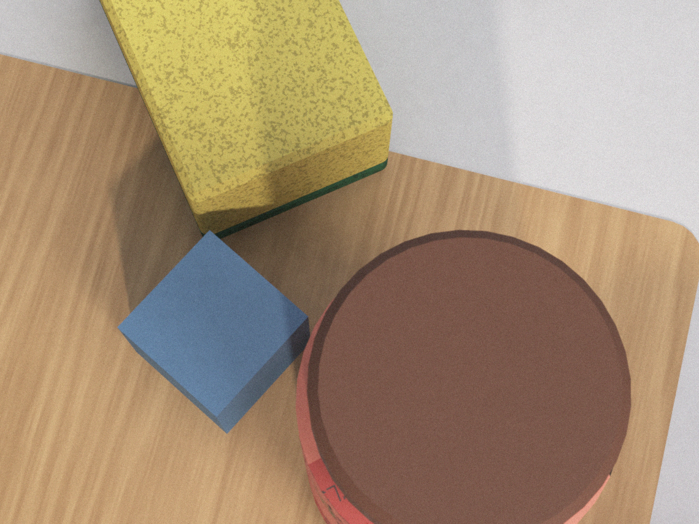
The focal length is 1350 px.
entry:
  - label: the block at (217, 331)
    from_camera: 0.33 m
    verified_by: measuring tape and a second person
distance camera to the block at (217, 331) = 0.33 m
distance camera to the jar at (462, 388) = 0.238 m
